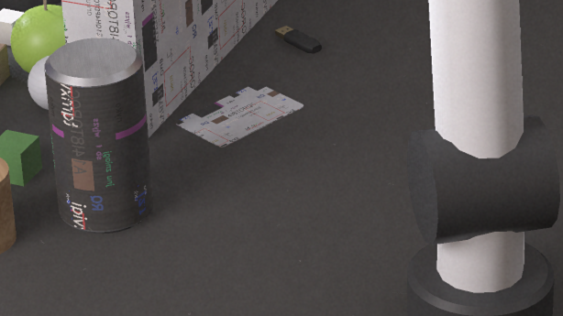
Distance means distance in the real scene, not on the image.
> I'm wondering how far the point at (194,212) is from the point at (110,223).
Roughly 6 centimeters in a straight line.
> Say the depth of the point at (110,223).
Roughly 137 centimeters.
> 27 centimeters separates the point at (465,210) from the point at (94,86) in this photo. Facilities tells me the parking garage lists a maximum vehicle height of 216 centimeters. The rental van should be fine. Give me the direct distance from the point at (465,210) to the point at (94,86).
I'll go with the given 27 centimeters.
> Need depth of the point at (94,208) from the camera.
The depth is 135 centimeters.
